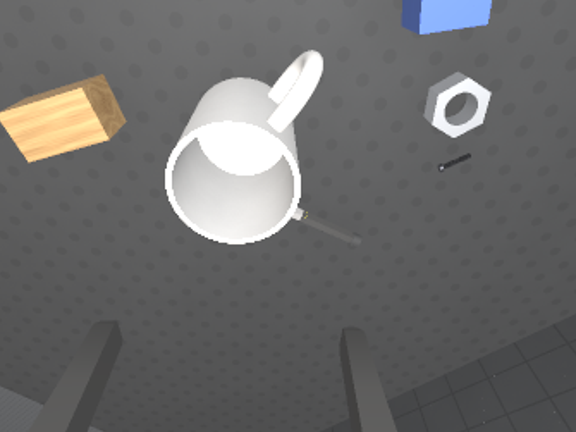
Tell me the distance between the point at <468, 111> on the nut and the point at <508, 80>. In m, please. 0.03
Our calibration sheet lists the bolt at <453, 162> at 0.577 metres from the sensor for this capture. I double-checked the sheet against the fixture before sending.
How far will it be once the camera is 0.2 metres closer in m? 0.377
